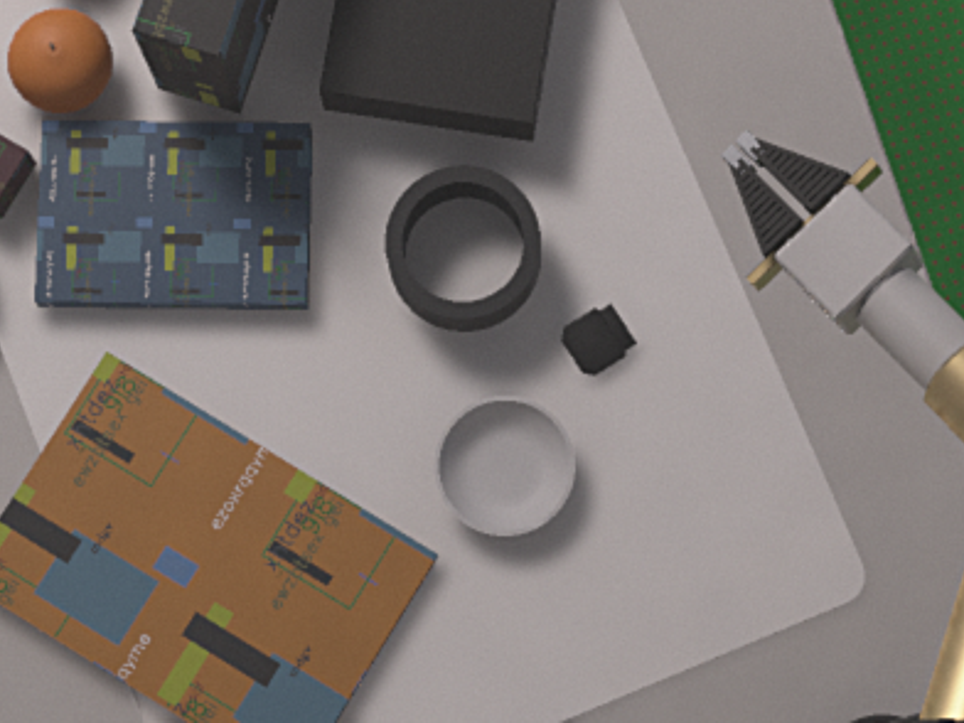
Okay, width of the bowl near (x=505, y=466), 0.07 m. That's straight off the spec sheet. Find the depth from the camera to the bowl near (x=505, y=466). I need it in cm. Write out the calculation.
True size: about 7.0 cm, as given
Edge pixels: (436, 466), (574, 466)
Size in pixels = 574 - 436 = 138 px
Focal length: about 3610 px
Distance = focal length * true size / size in pixels = 3610 * 7.0 / 138 = 183.1 cm
